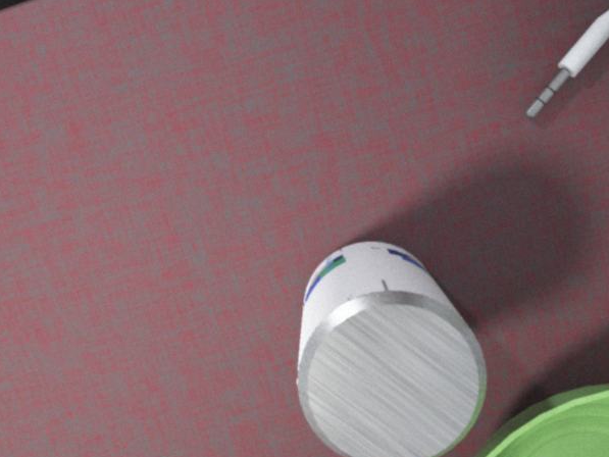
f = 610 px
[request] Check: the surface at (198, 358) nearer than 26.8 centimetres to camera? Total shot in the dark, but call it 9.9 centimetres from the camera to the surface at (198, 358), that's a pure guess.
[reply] no
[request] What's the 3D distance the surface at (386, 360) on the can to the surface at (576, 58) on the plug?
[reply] About 18.9 centimetres.
